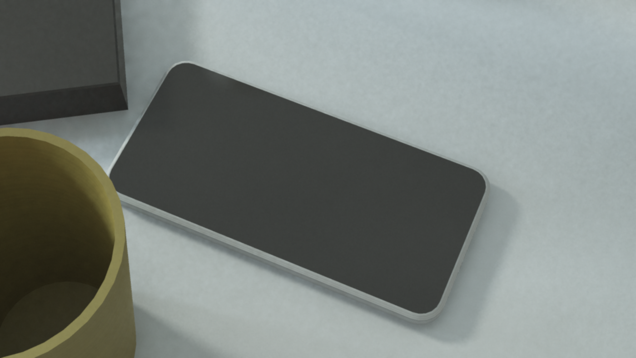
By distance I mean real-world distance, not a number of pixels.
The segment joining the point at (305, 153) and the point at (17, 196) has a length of 12 centimeters.
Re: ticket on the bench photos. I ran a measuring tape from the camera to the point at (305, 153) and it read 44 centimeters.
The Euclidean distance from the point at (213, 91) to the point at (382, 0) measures 9 centimeters.
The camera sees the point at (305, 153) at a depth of 44 centimeters.
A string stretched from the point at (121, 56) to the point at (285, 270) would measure 12 centimeters.
